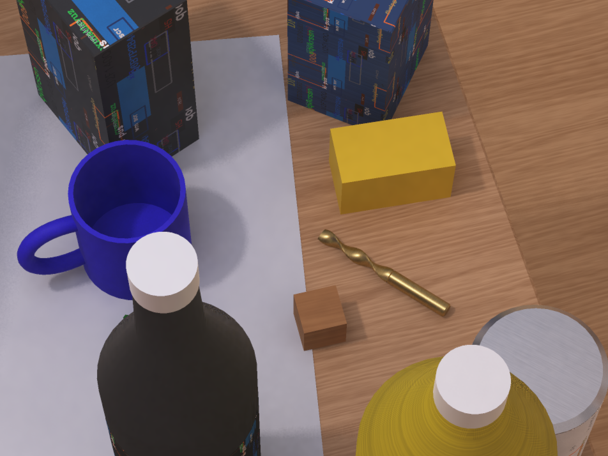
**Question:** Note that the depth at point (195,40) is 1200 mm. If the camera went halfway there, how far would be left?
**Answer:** 600 mm.

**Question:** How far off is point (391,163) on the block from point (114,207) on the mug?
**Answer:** Roughly 177 mm.

